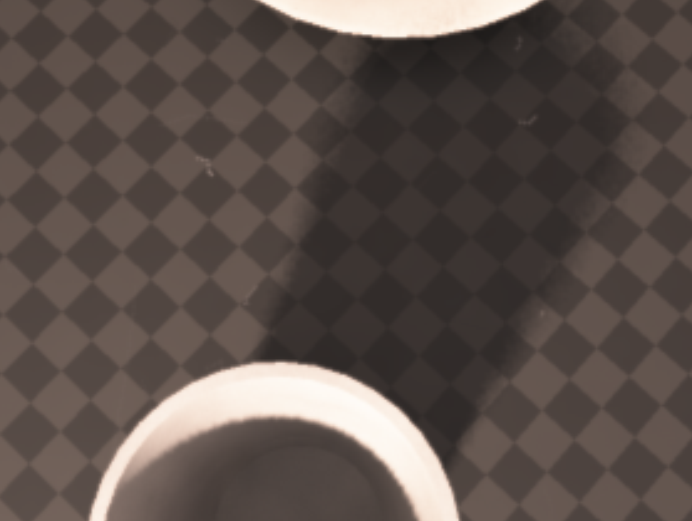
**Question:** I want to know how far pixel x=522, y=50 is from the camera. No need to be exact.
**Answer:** about 34 cm

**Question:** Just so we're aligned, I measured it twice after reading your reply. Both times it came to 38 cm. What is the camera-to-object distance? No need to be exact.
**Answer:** 38 cm

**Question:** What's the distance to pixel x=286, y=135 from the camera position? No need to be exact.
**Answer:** about 38 cm

